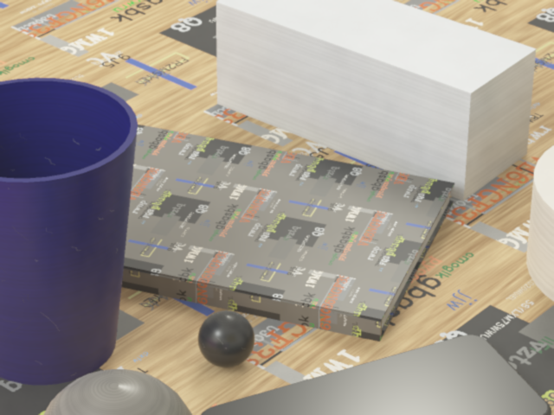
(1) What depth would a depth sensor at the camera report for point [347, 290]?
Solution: about 90.4 centimeters
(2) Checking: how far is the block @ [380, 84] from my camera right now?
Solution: about 99.9 centimeters
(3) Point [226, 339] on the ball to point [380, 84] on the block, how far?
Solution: about 20.3 centimeters
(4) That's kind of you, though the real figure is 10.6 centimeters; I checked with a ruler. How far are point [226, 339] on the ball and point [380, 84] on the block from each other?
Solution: 10.6 centimeters
